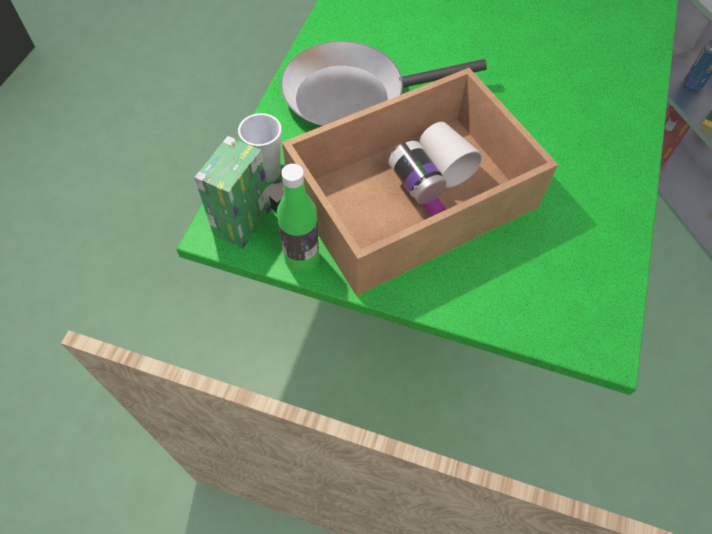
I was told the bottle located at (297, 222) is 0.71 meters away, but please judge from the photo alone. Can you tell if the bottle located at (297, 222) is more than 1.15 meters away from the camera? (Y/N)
N
